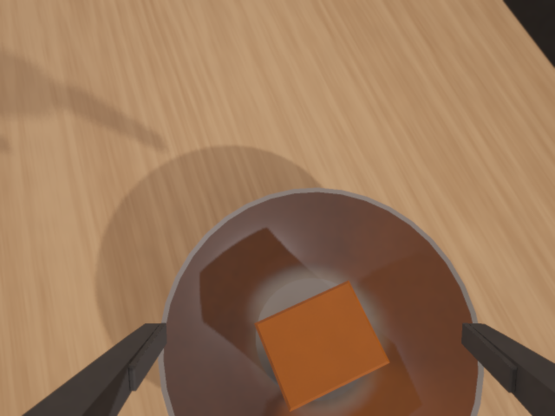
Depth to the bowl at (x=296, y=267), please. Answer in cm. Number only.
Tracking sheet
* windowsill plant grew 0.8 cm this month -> 26
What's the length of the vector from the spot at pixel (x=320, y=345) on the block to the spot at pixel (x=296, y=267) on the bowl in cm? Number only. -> 7.7
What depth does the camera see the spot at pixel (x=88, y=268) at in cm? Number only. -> 26.9
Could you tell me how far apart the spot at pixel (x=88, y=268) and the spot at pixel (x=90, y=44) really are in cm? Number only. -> 20.7
